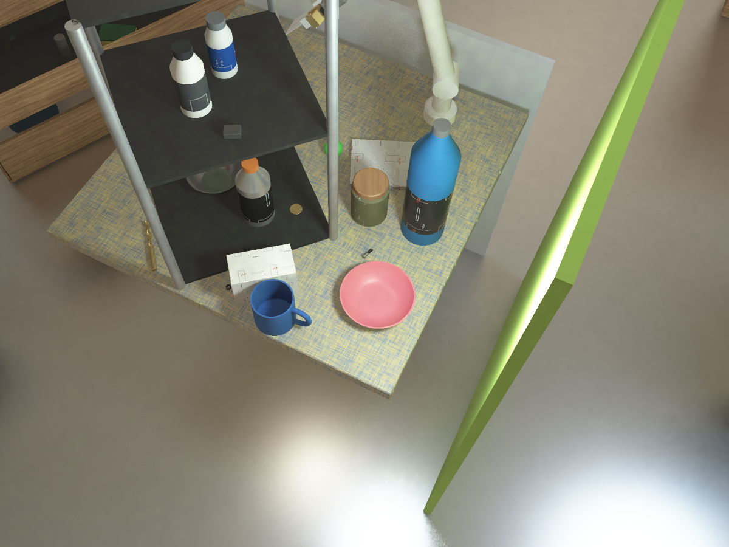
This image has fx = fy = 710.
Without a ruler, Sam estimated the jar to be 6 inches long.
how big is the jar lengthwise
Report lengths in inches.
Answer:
4.7 inches.
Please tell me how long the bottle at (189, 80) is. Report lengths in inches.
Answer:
5.1 inches.
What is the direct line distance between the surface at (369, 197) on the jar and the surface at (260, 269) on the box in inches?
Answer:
9.7 inches.
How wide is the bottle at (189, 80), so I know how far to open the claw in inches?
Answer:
1.9 inches.
